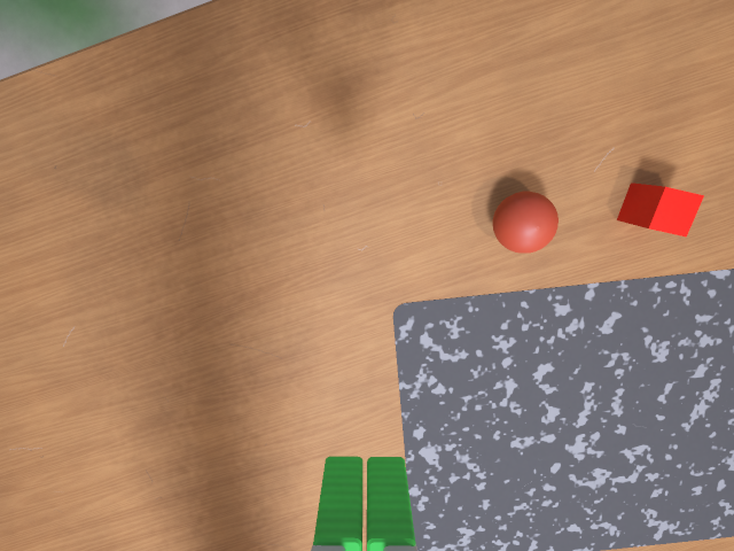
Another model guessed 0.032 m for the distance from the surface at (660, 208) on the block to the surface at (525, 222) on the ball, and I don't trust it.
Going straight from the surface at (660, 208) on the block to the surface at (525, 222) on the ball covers 0.085 m.
